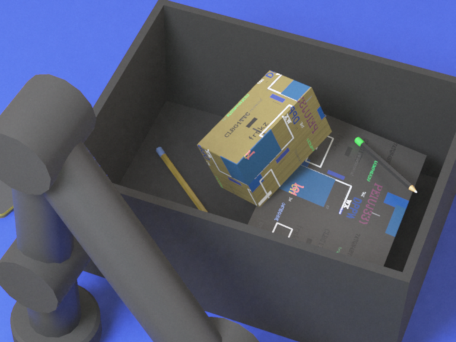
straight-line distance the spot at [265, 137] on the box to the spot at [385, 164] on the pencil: 0.5 feet
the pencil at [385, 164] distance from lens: 5.1 feet
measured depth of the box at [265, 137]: 4.9 feet
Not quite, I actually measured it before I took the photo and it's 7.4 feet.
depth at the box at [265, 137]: 7.4 feet
